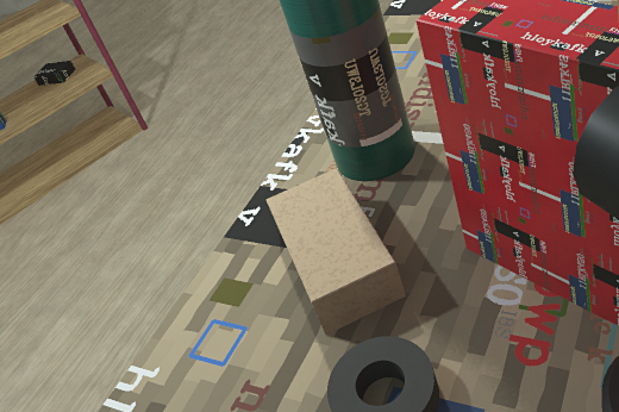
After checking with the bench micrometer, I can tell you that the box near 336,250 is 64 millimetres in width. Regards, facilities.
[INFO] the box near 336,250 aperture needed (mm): 64
